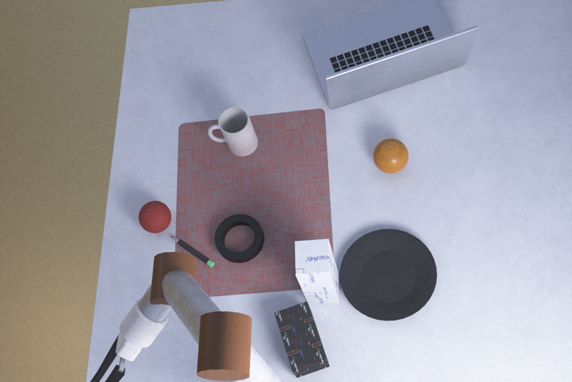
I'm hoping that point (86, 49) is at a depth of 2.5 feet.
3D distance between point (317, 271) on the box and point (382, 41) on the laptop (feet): 2.4
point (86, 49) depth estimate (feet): 10.8
